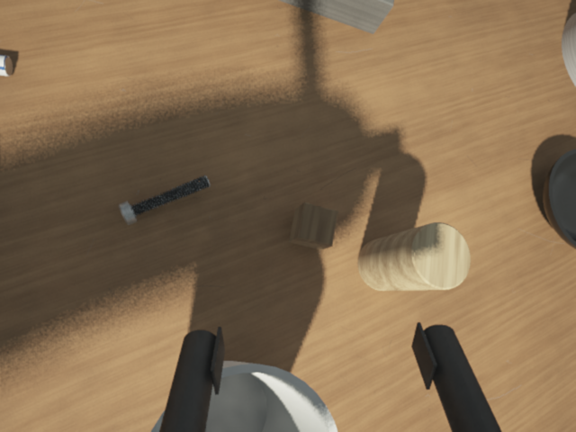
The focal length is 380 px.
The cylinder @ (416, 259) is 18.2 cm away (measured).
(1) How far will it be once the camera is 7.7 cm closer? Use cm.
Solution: 10.5 cm
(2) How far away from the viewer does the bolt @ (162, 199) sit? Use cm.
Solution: 21.2 cm
